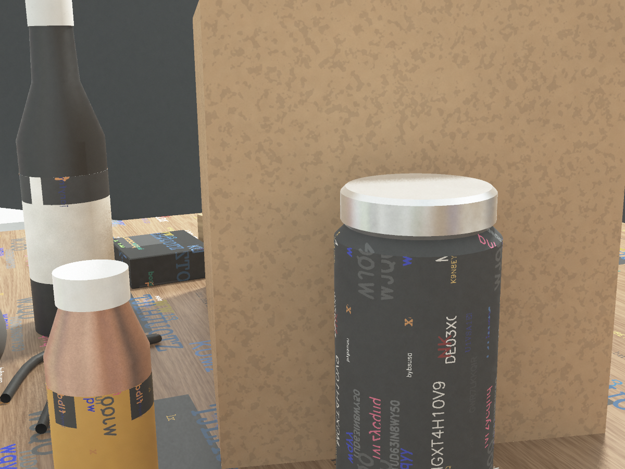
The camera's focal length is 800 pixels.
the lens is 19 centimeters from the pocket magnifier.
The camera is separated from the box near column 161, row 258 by 68 centimeters.
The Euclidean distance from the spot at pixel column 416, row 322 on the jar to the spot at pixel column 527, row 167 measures 12 centimeters.
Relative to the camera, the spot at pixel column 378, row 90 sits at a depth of 36 centimeters.
